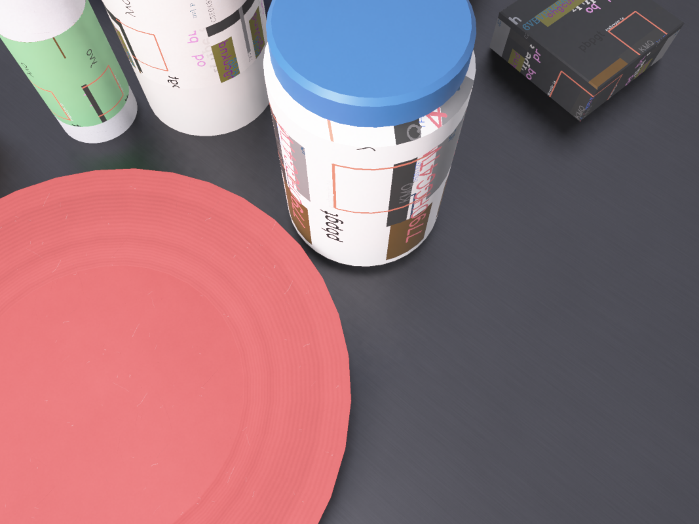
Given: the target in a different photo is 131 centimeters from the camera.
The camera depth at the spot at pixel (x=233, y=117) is 33.8 centimeters.
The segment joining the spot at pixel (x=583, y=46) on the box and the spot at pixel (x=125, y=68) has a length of 26.6 centimeters.
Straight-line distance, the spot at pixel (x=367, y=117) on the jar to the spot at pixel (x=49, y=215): 19.3 centimeters.
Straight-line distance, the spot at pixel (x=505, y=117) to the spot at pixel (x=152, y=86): 19.6 centimeters.
